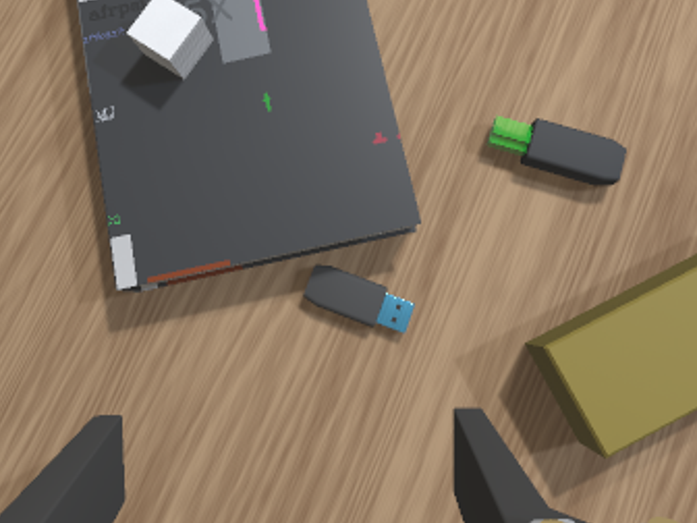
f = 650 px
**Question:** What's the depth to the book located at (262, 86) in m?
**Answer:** 0.247 m

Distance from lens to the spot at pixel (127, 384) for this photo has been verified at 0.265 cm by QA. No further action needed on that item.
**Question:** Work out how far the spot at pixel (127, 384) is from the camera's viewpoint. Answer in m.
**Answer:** About 0.265 m, going by the photo. Is 0.265 cm a typo?

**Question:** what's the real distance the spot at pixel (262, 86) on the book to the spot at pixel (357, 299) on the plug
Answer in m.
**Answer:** 0.092 m

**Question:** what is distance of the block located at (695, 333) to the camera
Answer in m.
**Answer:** 0.23 m

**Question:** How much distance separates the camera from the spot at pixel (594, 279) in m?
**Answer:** 0.262 m

